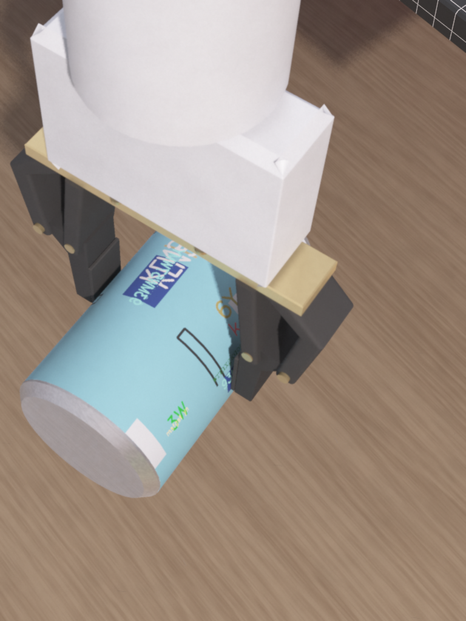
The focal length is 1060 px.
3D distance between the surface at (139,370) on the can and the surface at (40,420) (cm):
4.9
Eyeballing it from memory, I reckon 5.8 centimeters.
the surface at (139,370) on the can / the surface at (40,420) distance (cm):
4.9
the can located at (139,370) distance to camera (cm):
38.3
